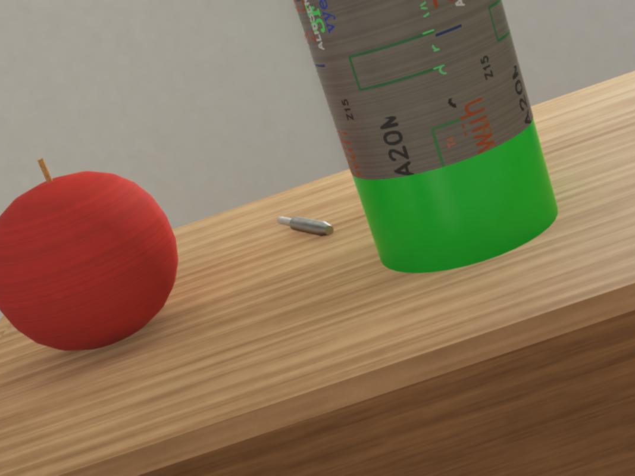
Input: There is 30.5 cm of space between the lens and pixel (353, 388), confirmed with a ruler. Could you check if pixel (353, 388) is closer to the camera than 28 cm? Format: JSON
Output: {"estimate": false}
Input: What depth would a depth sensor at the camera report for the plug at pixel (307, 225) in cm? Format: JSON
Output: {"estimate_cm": 46.3}
